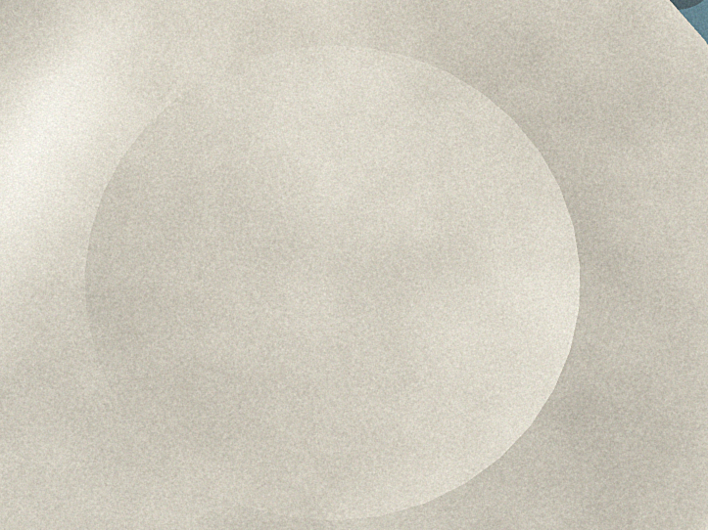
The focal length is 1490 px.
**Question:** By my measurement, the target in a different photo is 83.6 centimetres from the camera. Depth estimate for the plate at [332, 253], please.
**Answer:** 31.3 centimetres

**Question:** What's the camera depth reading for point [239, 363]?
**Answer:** 30.6 centimetres

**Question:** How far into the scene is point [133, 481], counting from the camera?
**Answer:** 29.5 centimetres

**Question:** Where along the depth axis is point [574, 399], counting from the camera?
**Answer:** 30.2 centimetres

